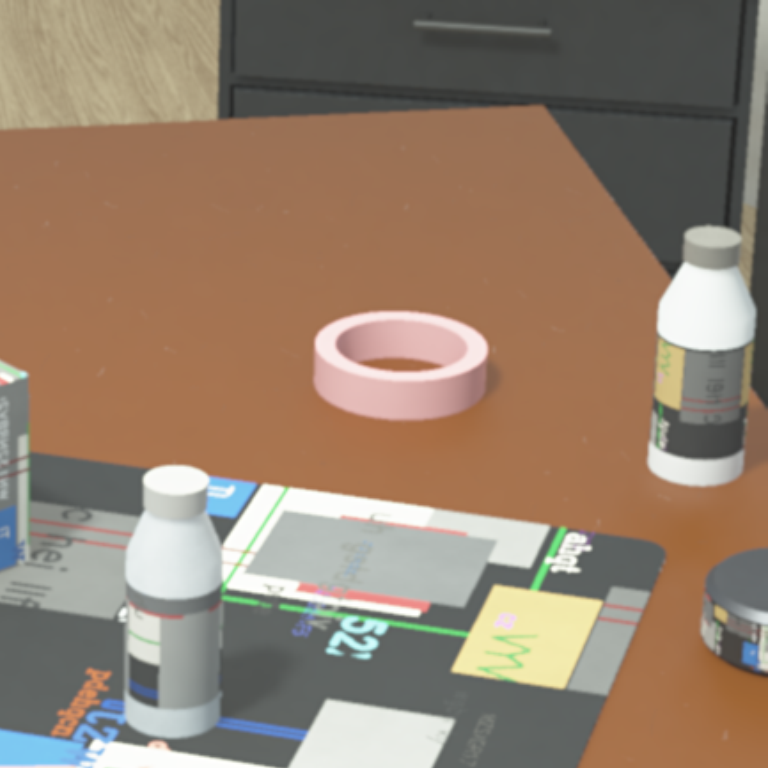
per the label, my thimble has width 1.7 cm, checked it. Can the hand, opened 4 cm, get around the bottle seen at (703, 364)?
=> no
